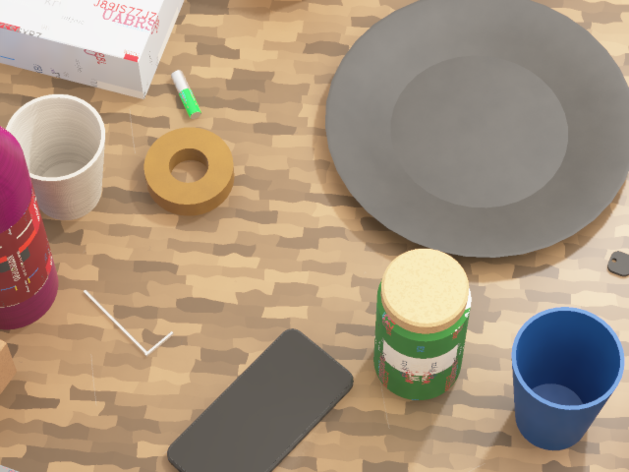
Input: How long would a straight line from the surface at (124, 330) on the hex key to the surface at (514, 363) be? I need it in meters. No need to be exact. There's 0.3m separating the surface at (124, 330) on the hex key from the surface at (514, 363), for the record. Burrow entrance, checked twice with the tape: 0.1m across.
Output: 0.3m.
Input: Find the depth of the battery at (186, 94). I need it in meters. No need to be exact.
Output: ~1.5m.
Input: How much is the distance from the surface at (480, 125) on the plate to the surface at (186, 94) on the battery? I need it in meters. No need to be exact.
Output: ~0.2m.
